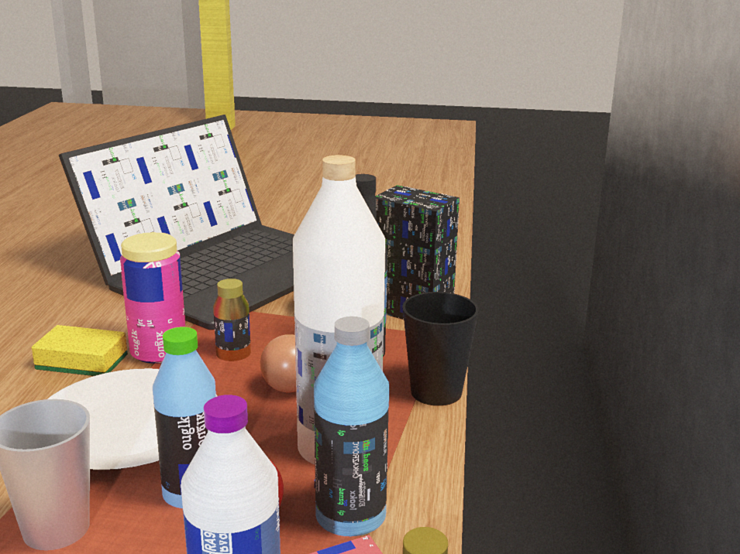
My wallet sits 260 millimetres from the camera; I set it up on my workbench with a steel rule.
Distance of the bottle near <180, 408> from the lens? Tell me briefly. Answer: About 794 millimetres.
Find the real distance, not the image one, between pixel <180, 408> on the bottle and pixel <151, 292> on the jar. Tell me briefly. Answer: Close to 286 millimetres.
